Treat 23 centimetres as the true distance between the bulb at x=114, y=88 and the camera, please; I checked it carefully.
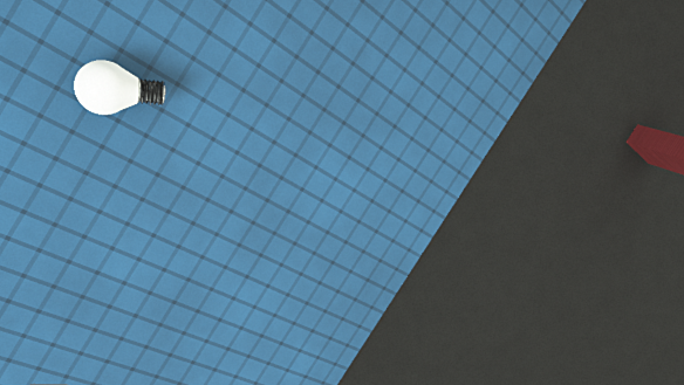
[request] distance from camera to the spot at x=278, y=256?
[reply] 30.7 centimetres.
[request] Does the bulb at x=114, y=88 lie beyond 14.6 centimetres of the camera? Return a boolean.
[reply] true
